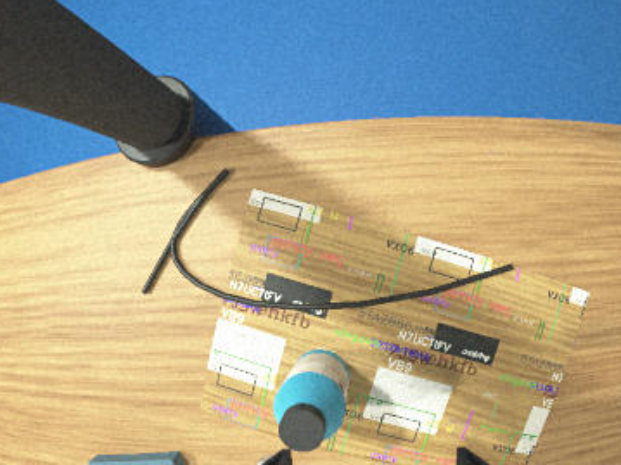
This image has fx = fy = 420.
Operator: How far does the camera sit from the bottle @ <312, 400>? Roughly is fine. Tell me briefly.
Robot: The camera depth at the bottle @ <312, 400> is 0.26 m.
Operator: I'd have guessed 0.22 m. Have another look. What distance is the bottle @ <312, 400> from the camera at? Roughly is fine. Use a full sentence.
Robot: Seen from the camera, the bottle @ <312, 400> lies at a depth of 0.26 m.
